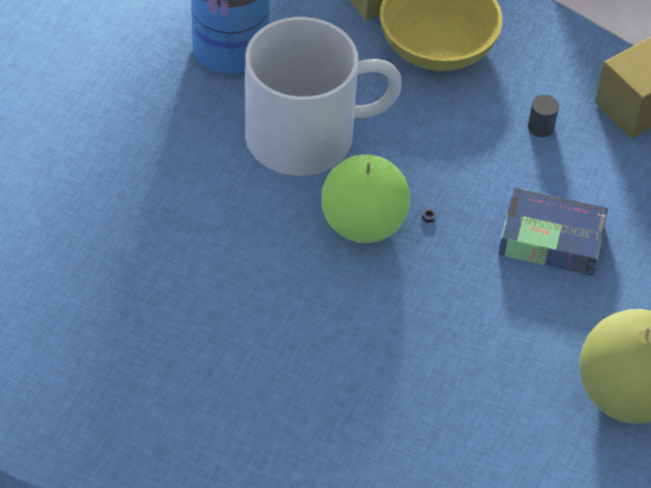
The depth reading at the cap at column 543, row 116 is 1.48 m.
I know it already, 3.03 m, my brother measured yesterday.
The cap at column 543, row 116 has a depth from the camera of 3.03 m.
